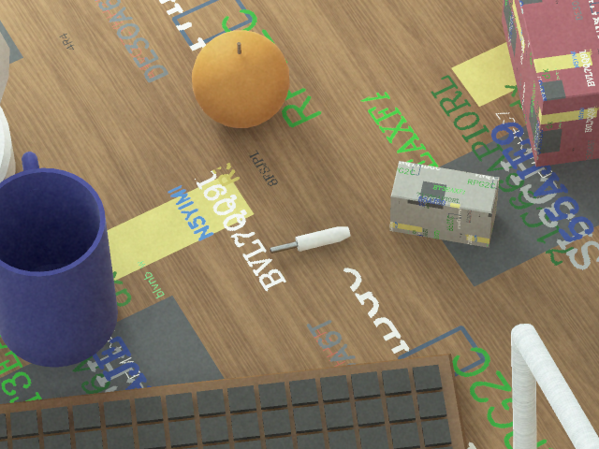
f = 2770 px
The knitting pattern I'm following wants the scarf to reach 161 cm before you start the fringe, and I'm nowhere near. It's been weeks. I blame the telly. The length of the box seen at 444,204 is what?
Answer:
My estimate is 7 cm.
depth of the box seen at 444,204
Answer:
The depth is 173 cm.
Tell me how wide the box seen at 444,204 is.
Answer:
That'd be about 5 cm.
